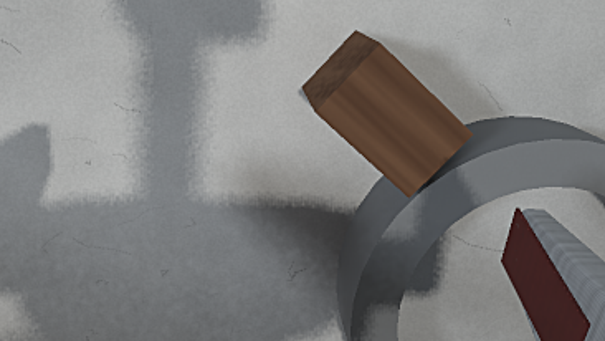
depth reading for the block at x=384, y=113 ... 14 cm
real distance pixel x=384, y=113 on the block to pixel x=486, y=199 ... 4 cm
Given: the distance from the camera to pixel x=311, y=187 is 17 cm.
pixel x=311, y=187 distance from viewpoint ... 17 cm
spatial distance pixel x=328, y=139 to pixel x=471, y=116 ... 4 cm
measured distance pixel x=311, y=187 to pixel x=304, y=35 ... 4 cm
